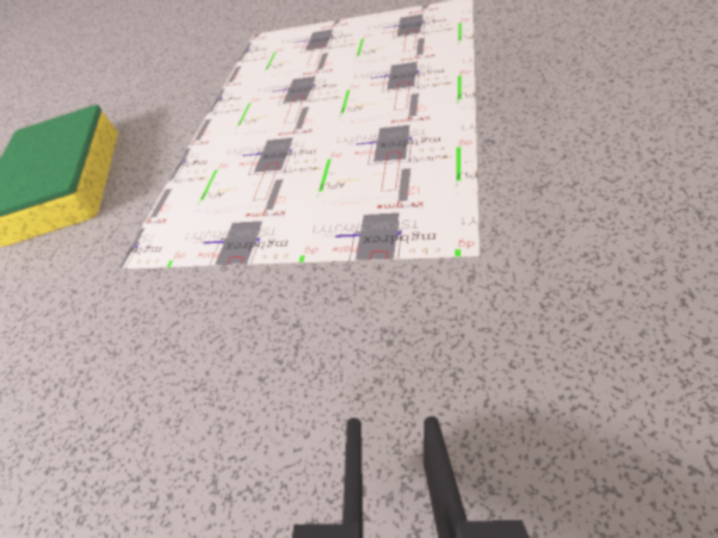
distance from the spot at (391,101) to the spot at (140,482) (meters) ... 0.274
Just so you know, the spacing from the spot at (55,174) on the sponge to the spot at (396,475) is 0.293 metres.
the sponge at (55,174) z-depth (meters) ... 0.312
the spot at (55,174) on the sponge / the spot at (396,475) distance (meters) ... 0.293
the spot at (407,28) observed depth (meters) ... 0.398
